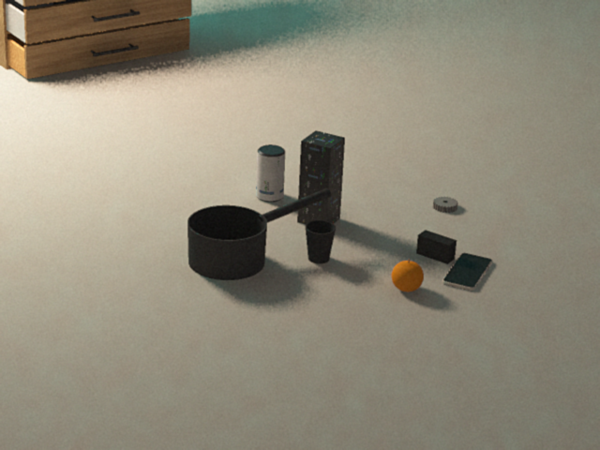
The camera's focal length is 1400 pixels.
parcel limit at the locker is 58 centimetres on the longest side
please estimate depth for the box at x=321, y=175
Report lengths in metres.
3.12
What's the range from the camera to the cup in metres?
2.99
